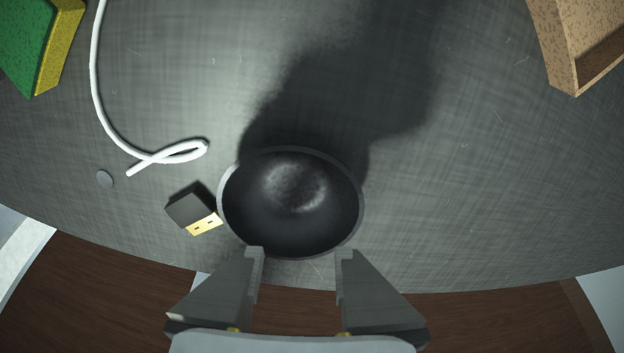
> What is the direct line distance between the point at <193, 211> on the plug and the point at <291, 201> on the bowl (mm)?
69 mm
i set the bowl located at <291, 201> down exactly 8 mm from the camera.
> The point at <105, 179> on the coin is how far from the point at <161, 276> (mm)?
475 mm
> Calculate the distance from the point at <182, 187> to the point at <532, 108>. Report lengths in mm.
252 mm
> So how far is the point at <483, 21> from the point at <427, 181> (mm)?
110 mm
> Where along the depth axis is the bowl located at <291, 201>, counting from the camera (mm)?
I think there's been a mix-up: it looks like 175 mm, not 8 mm.
